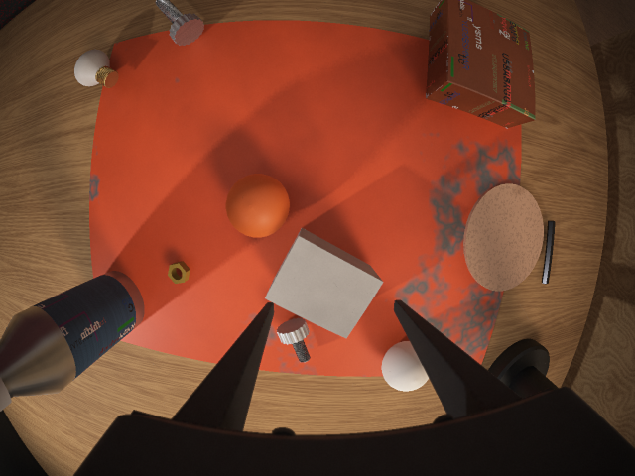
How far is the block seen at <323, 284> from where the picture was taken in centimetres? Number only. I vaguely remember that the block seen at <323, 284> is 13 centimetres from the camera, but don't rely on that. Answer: 16.8
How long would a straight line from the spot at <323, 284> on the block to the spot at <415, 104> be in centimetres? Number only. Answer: 15.4
